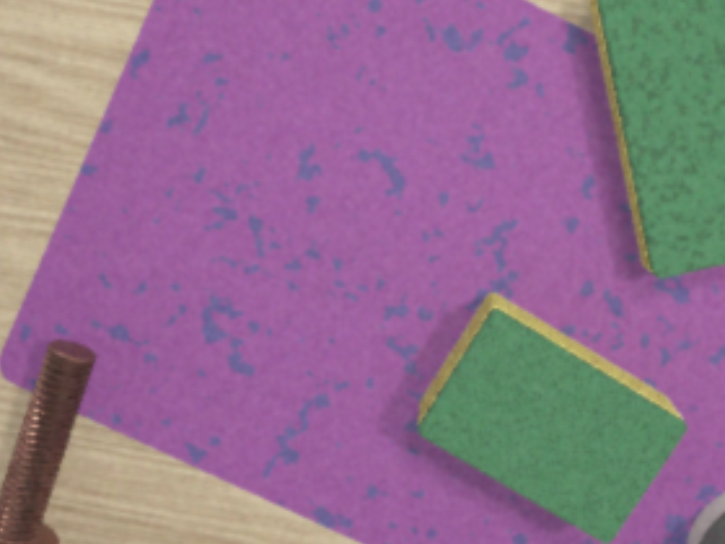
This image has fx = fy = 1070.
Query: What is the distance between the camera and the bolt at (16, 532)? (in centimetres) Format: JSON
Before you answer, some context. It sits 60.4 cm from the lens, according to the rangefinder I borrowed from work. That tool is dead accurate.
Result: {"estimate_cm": 60.4}
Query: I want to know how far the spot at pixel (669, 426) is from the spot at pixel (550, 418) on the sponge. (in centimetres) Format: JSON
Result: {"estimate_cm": 6.3}
